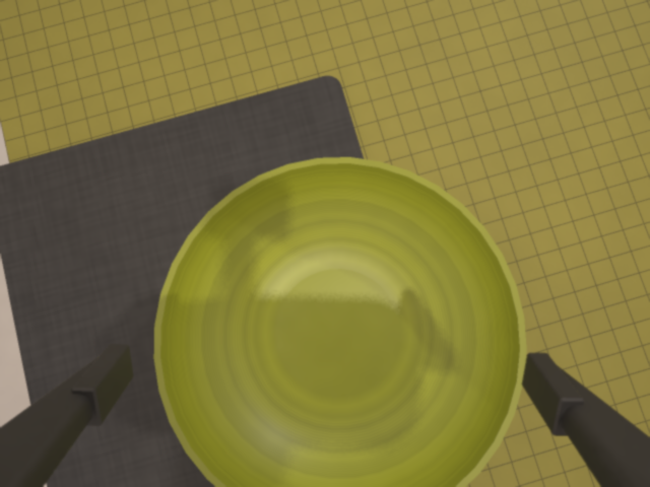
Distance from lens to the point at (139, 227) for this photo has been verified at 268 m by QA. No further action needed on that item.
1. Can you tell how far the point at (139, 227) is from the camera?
268 m can't be right. It looks like about 268 millimeters.
